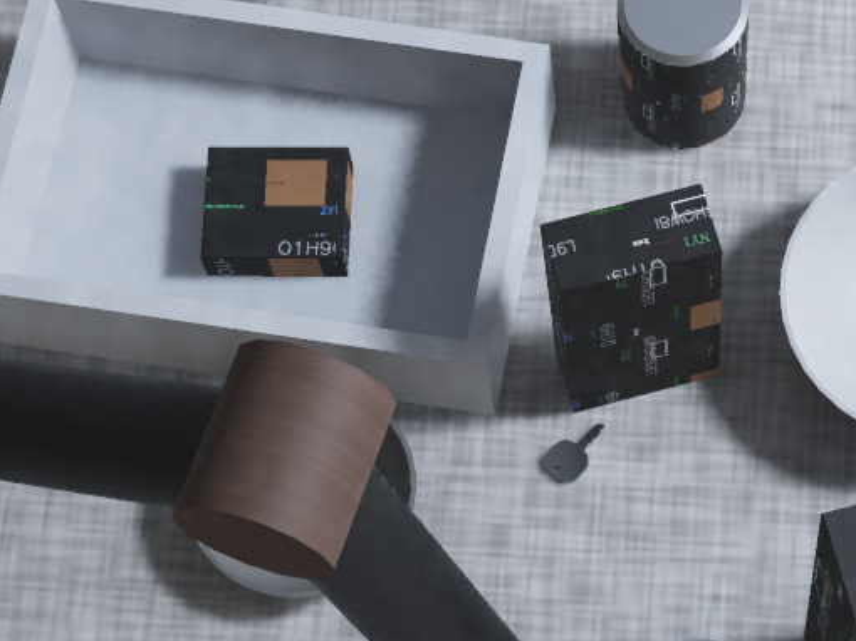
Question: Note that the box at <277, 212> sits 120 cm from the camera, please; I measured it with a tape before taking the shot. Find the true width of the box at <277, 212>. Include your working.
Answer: Distance from the camera: about 120.0 cm (as stated)
Edges: (203, 212), (349, 212)
Size in the image = 349 - 203 = 146 px
Focal length: about 2640 px
Physical size = distance from the camera * size in the image / focal length = 120.0 * 146 / 2640 = 6.6 cm
